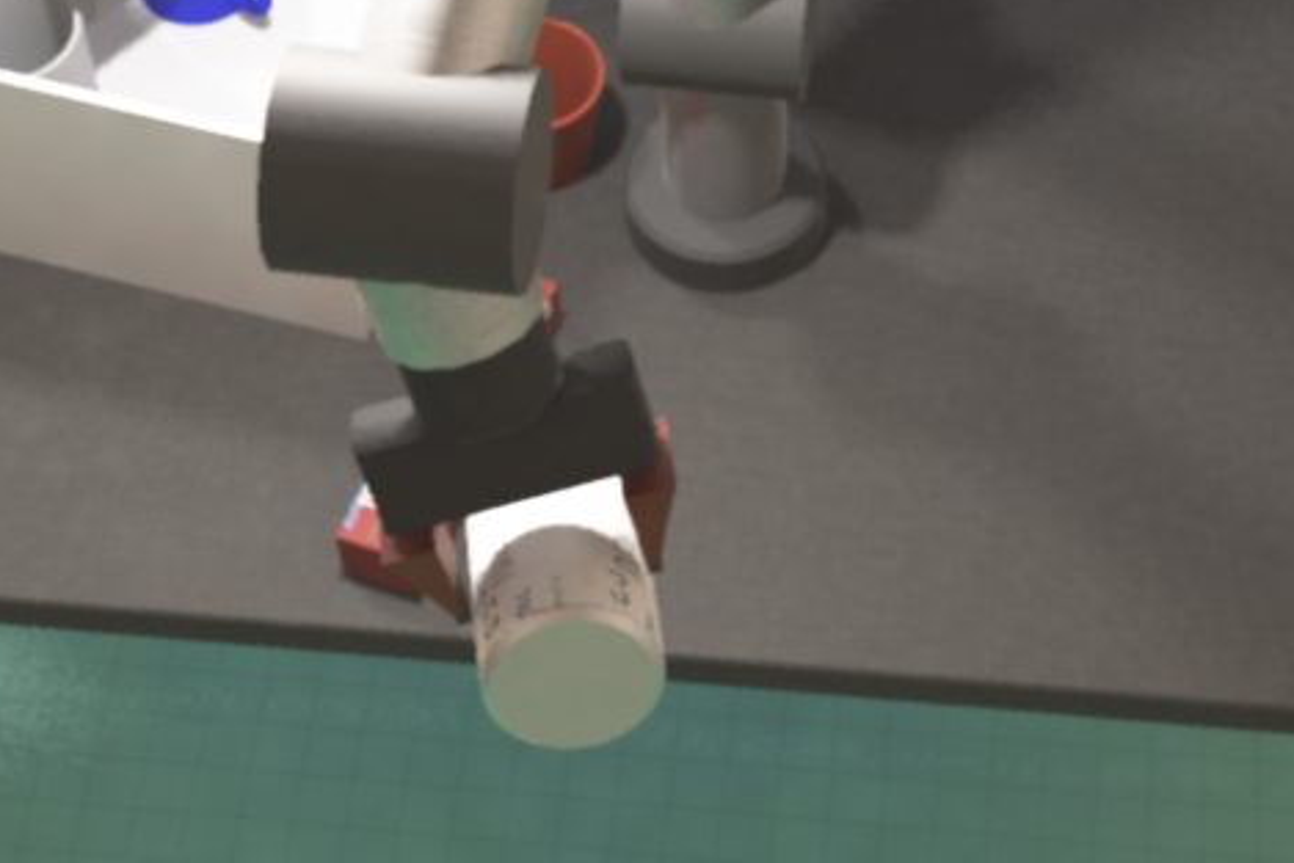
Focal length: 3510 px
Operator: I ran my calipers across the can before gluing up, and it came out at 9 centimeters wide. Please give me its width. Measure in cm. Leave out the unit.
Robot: 9
